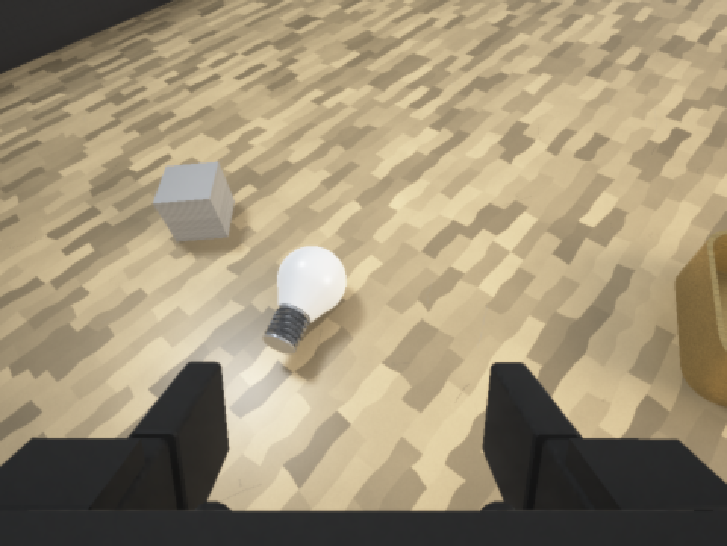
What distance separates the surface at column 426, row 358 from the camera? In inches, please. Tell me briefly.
The distance from the camera to the surface at column 426, row 358 is 7.9 in.
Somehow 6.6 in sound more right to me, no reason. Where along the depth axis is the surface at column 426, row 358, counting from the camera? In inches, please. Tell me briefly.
The camera is separated from the surface at column 426, row 358 by 7.9 in.
